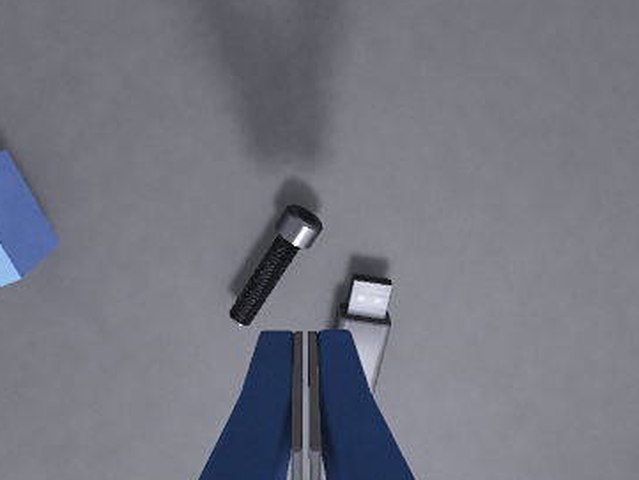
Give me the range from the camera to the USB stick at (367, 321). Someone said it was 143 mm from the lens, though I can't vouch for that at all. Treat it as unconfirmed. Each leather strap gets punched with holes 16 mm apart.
about 163 mm
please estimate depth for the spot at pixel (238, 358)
about 179 mm
